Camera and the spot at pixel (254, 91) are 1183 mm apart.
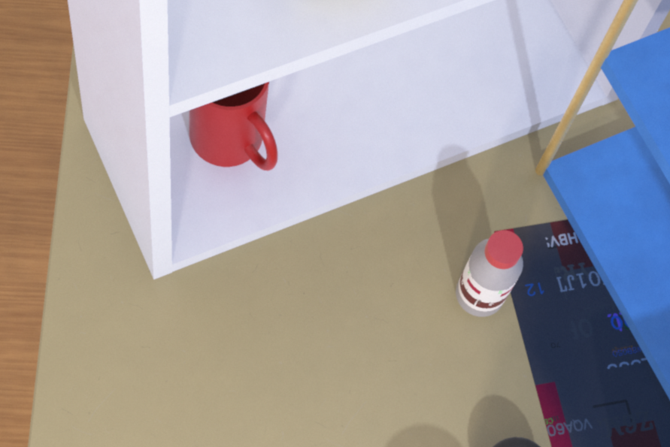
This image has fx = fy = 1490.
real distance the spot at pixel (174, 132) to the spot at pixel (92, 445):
261 mm.
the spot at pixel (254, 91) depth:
1183 mm.
